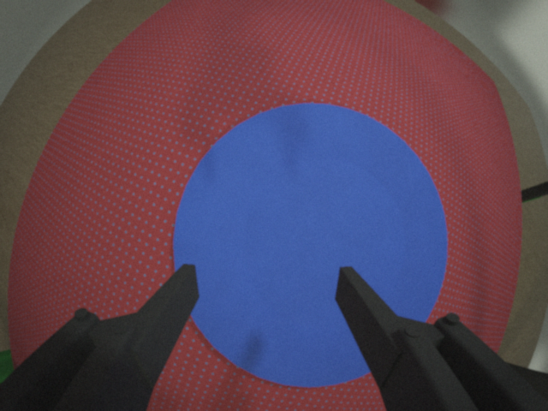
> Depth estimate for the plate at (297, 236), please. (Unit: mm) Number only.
172
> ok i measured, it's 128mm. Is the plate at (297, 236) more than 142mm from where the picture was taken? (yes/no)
no
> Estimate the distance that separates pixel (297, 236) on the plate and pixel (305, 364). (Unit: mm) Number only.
83
